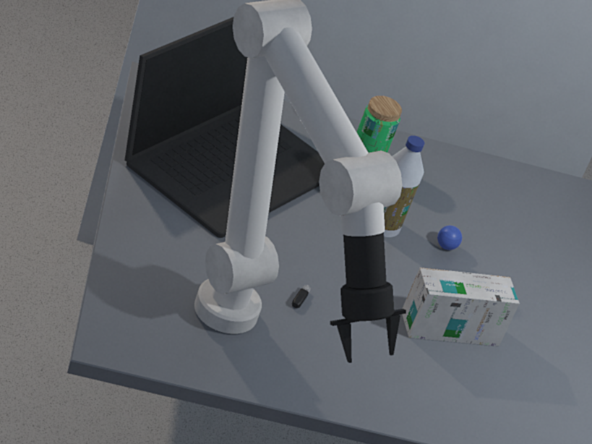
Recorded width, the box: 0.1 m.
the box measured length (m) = 0.15
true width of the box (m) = 0.1
